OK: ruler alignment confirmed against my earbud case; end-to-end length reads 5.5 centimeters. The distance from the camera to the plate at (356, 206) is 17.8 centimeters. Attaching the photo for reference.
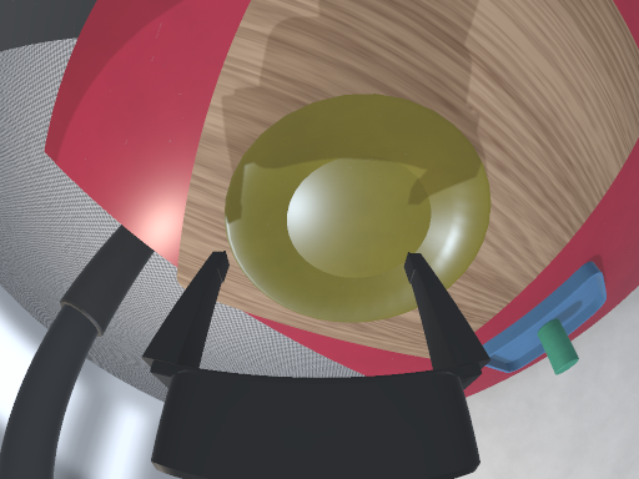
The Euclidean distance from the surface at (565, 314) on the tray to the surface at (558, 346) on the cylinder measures 6.2 centimeters.
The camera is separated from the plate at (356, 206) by 17.8 centimeters.
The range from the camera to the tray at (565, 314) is 27.3 centimeters.
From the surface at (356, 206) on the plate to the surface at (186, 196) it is 12.4 centimeters.
